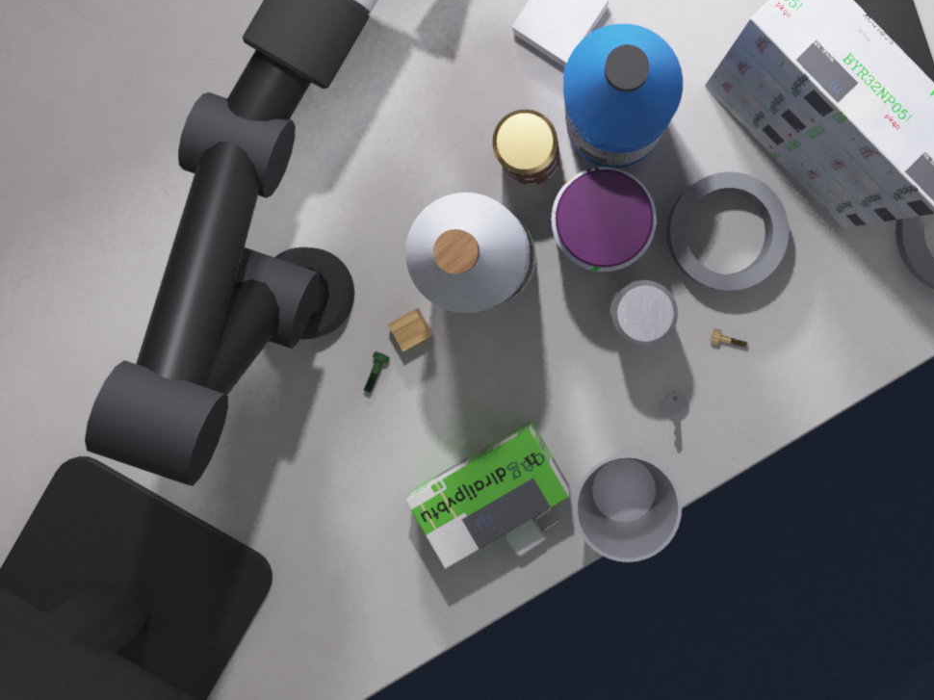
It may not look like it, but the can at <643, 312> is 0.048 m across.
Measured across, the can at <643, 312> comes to 0.048 m.
